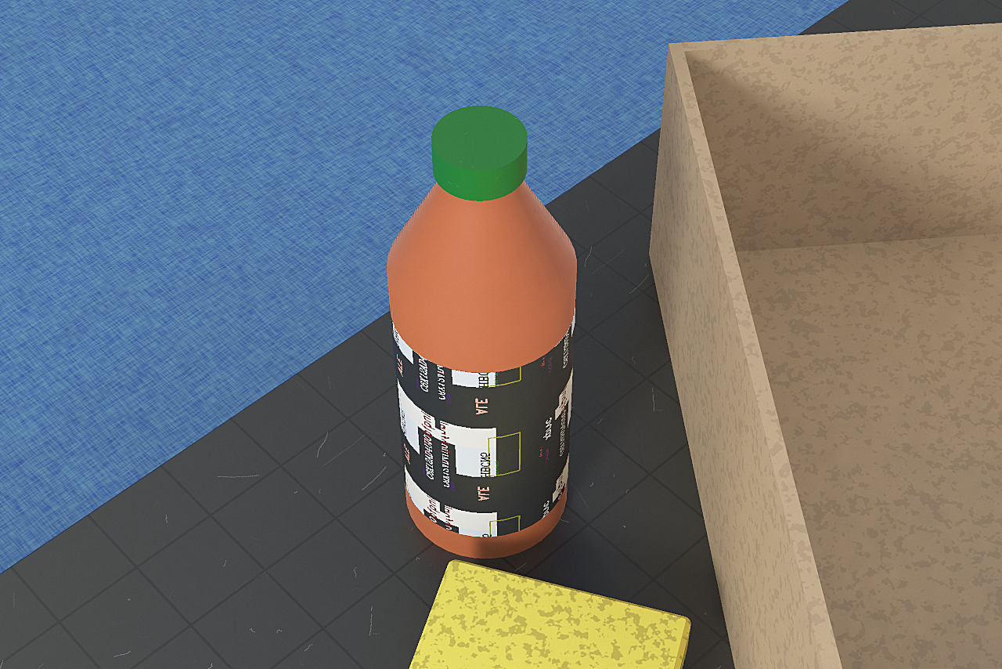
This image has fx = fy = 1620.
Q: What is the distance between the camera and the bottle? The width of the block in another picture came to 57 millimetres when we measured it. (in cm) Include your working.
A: Physical span ≈ 6.2 cm
Endpoints: (391, 332), (574, 332)
Span in the image = 574 − 391 = 183 px
Depth = focal length × physical span ÷ span in the image = 1620 × 6.2 ÷ 183 = 54.9 cm
